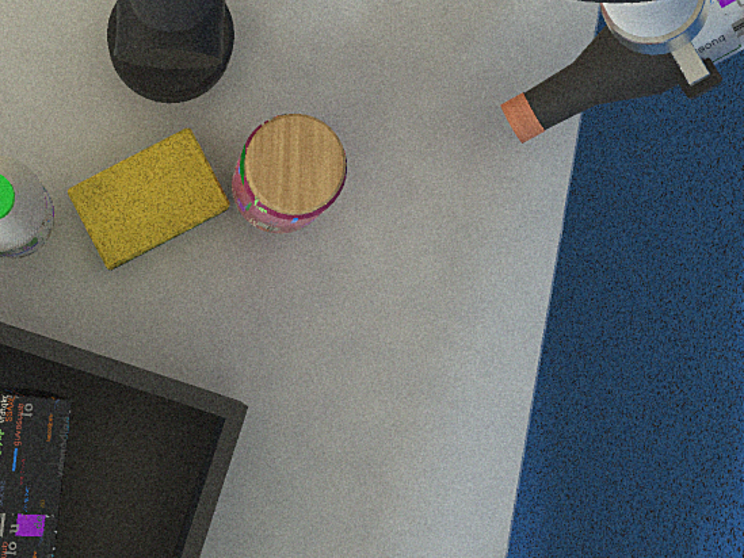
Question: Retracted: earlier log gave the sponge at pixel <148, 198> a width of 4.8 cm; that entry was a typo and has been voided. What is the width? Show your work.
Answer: Depth ≈ 113.9 cm
Opposite edges: (128, 159), (170, 239)
Span in the image = √((170 − 128)² + (239 − 159)²) = 90 px
Focal length ≈ 1620 px
Physical span = depth × span in the image ÷ focal length = 113.9 × 90 ÷ 1620 = 6.3 cm
